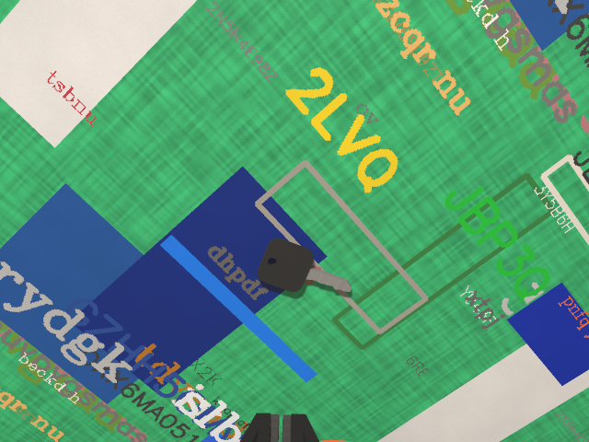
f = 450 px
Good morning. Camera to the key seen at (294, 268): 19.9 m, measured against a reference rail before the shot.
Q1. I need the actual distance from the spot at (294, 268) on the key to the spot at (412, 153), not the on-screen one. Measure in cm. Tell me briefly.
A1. It comes to 7 centimetres.

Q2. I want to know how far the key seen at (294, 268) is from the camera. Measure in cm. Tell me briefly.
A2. 19.9 m can't be right. It looks like about 19.9 centimetres.

